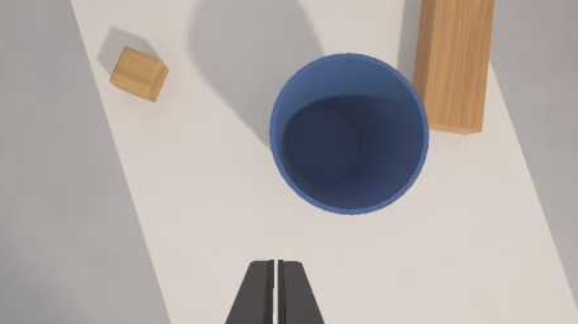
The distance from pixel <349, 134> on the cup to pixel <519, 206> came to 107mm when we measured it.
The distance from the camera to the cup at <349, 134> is 215mm.
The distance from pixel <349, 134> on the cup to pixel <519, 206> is 107mm.
